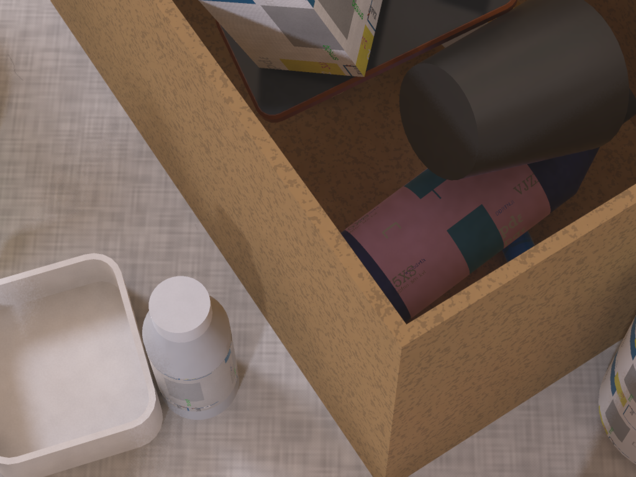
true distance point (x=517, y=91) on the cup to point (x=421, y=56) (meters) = 0.214
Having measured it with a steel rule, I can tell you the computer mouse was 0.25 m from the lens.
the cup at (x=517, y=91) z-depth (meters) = 0.663
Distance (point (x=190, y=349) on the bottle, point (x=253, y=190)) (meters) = 0.094
